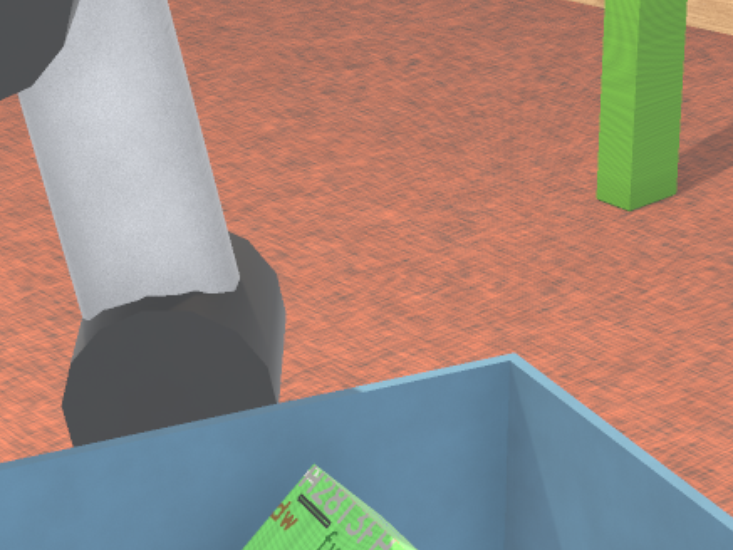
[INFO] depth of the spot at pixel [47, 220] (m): 3.66
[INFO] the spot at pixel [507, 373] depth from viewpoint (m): 1.31
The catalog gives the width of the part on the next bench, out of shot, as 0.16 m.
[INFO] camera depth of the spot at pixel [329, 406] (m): 1.27
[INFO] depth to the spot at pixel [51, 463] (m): 1.21
